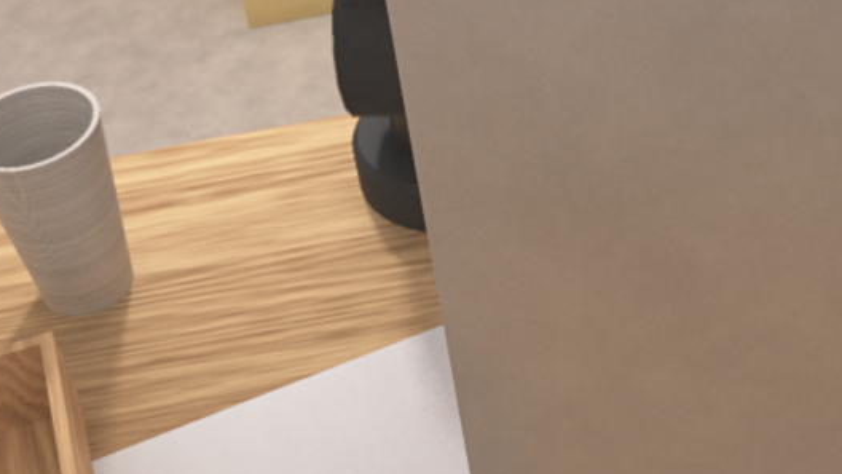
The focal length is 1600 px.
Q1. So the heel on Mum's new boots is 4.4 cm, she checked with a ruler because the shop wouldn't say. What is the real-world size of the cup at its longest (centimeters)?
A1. 12.7

